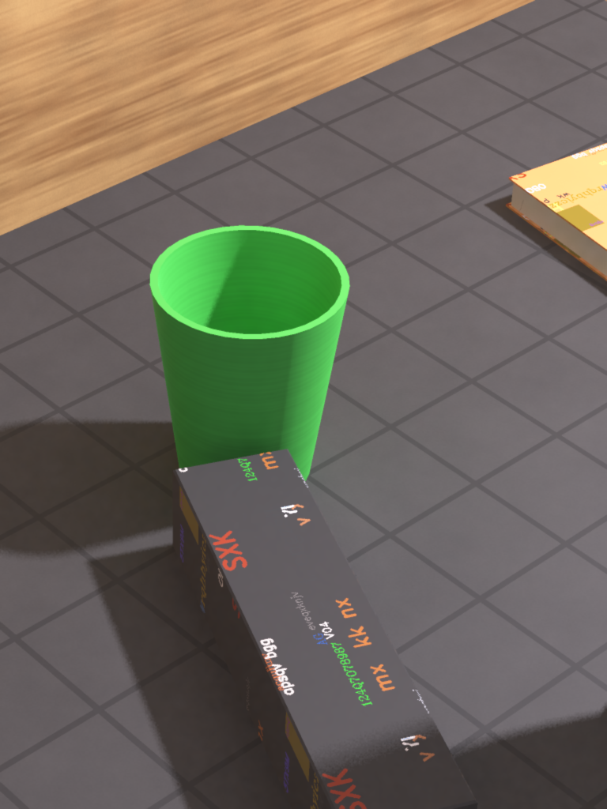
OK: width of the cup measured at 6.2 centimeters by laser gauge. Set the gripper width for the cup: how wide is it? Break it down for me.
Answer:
Actual span = 6.2 cm, as given
No estimate is needed, so the answer is 6.2 cm.
